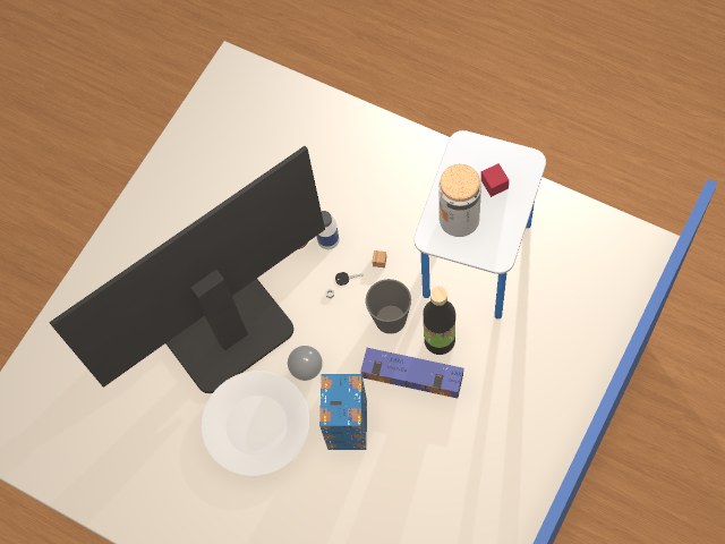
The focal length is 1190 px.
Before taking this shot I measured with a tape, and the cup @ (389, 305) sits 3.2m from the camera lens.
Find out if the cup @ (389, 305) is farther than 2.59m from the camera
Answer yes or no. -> yes
